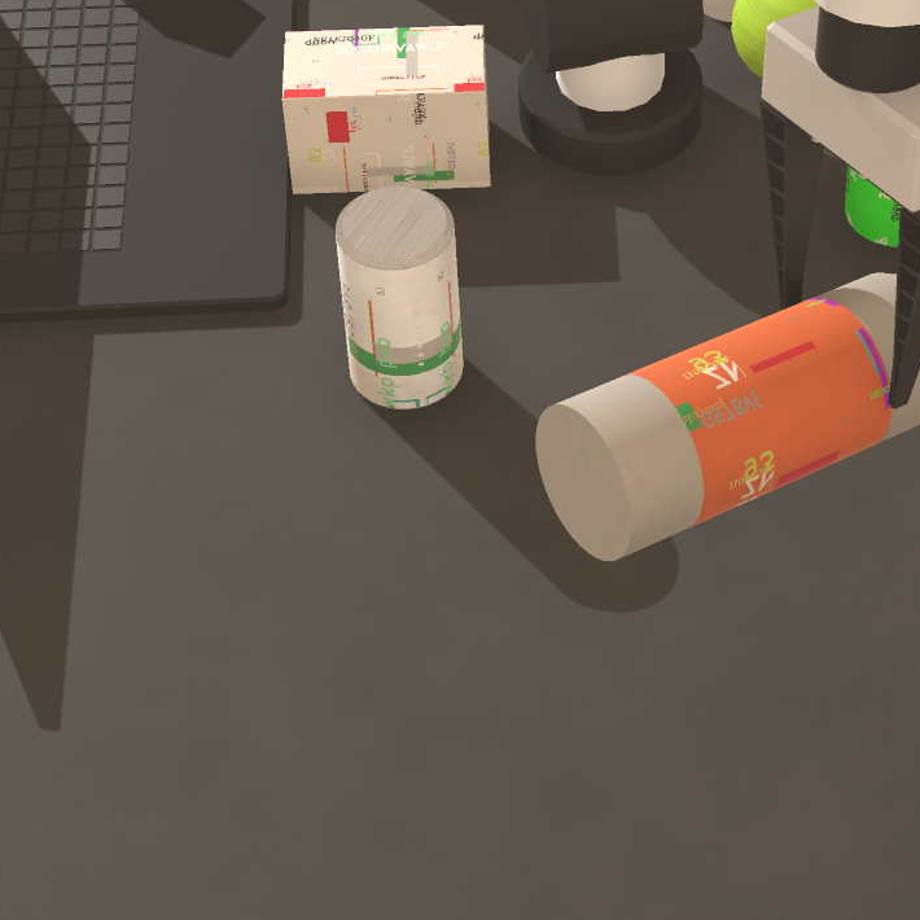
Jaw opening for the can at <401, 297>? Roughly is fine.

I'd put it at 6 centimetres.

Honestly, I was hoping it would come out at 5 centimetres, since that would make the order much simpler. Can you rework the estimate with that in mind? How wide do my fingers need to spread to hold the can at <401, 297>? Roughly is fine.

6 centimetres

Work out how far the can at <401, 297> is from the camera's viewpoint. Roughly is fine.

It's roughly 169 centimetres from the lens.

